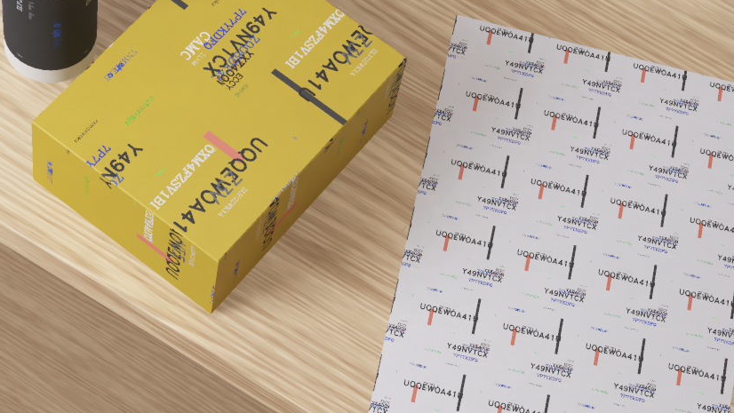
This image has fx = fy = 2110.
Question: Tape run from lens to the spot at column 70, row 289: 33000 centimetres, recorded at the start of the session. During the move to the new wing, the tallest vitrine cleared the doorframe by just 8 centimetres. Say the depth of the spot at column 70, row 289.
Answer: It looks closer to 219 centimetres, so I'd double-check that 33000 centimetres.

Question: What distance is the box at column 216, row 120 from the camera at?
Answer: Roughly 122 centimetres.

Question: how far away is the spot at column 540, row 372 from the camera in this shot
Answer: The depth is 125 centimetres.

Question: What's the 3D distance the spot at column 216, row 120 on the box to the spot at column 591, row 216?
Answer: Roughly 25 centimetres in a straight line.

